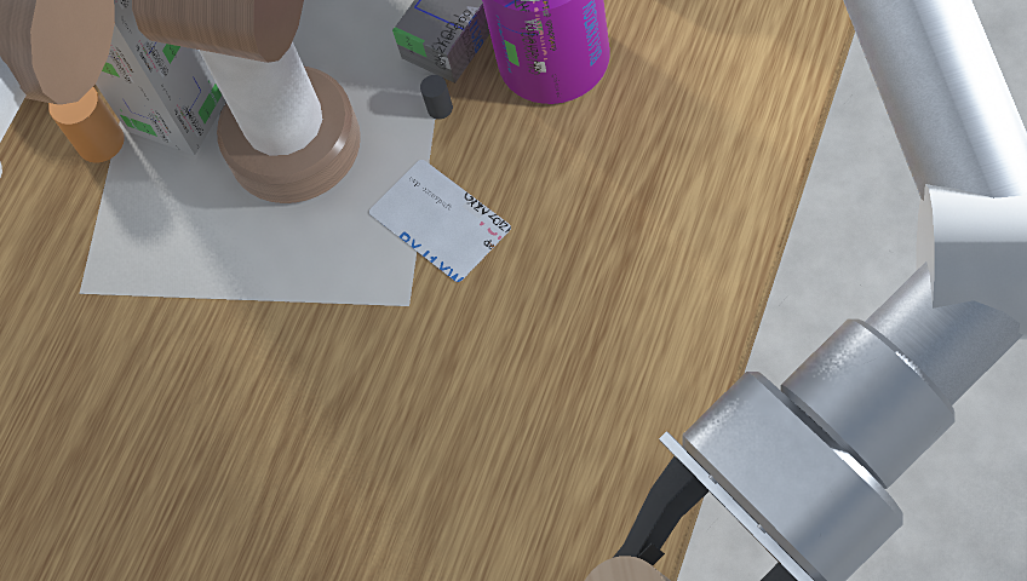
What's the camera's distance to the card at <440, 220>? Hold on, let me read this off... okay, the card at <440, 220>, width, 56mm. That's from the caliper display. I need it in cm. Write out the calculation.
Actual size = 5.6 cm (your figure)
Endpoints: (416, 249), (463, 190)
Apparent size = √((463 − 416)² + (249 − 190)²) = 75 px
Focal length ≈ 1580 px
Depth = focal length × actual size / apparent size = 1580 × 5.6 / 75 = 118.0 cm
